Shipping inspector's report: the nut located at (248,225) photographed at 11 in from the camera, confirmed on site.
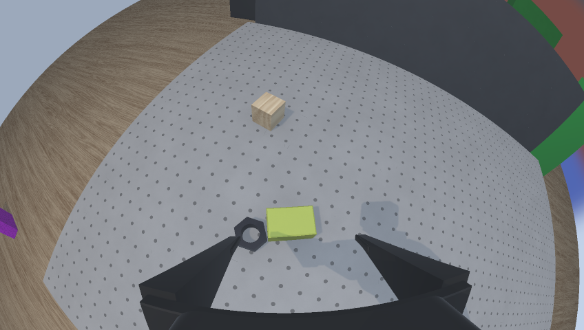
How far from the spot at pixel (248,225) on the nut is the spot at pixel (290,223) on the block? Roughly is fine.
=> Roughly 2 in.
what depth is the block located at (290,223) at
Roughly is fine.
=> Roughly 11 in.
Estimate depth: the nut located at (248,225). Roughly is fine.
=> 11 in.
